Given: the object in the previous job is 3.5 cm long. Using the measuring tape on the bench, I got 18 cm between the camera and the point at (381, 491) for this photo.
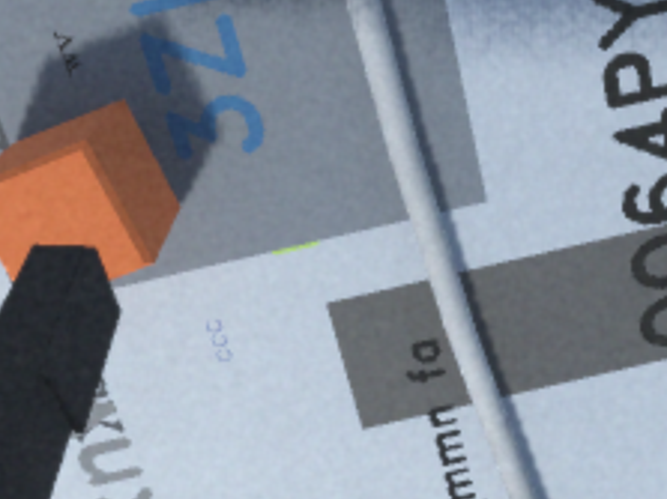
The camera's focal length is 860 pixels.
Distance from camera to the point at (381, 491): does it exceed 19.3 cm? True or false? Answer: false
